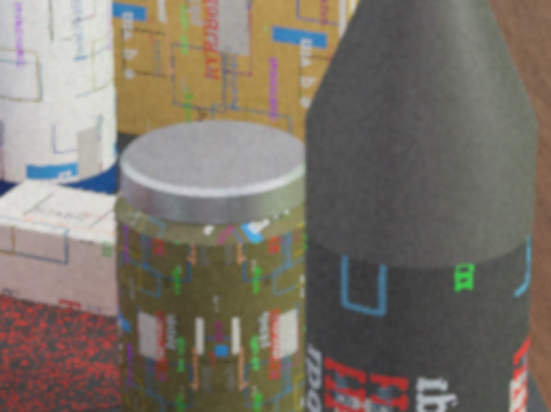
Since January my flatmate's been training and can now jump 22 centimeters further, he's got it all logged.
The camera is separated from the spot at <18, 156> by 116.3 centimeters.
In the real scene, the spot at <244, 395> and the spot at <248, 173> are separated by 8.5 centimeters, point to point.
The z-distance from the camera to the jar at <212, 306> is 88.2 centimeters.
